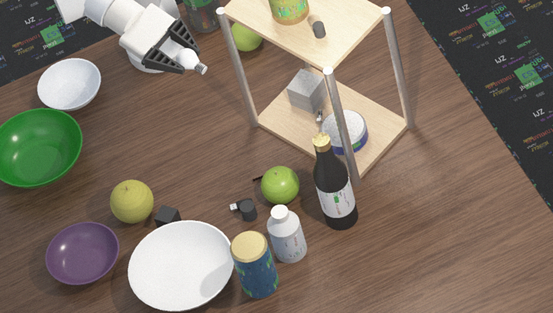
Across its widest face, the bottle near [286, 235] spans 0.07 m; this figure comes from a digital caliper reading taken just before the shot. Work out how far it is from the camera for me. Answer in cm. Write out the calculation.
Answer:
True span: about 7.0 cm, as given
Opposite edges: (271, 238), (301, 229)
Span in the image = sqrt((301 - 271)^2 + (238 - 229)^2) = 31 px
Focal length: about 2210 px
Distance from the camera = focal length * true span / span in the image = 2210 * 7.0 / 31 = 499.0 cm
